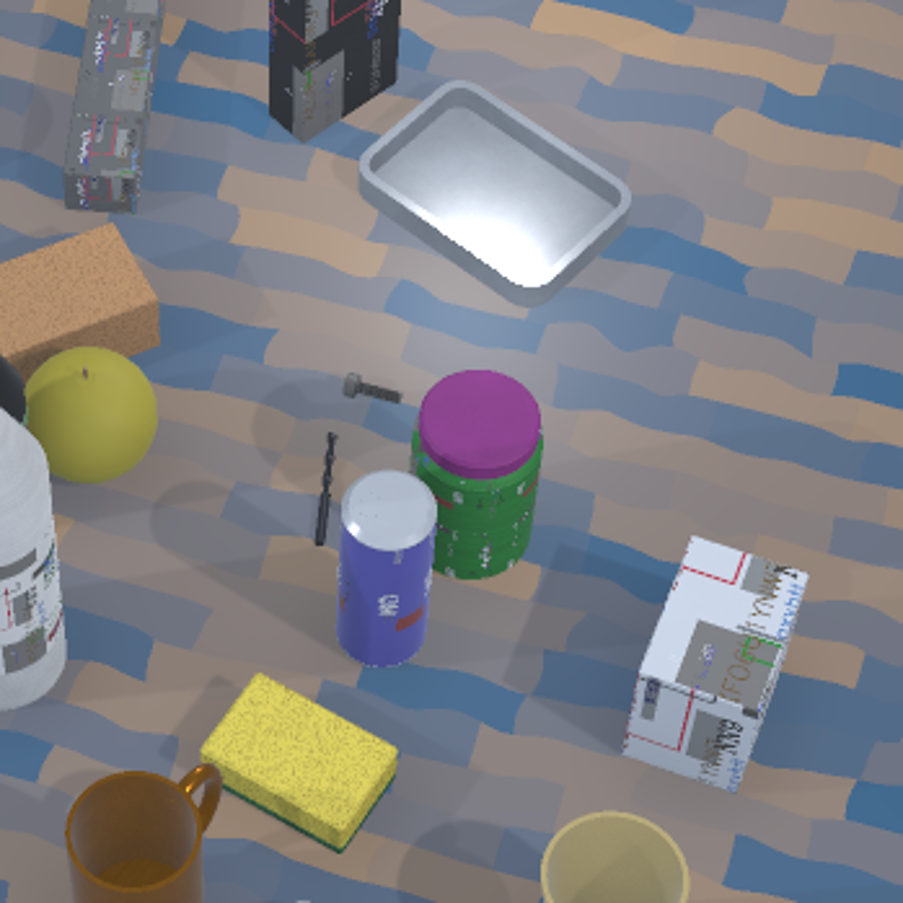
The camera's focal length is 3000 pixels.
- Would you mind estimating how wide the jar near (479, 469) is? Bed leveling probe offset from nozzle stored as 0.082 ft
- 0.2 ft
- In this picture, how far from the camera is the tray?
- 6.4 ft
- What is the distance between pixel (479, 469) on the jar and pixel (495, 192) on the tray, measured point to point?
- 1 ft
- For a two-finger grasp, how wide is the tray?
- 0.5 ft
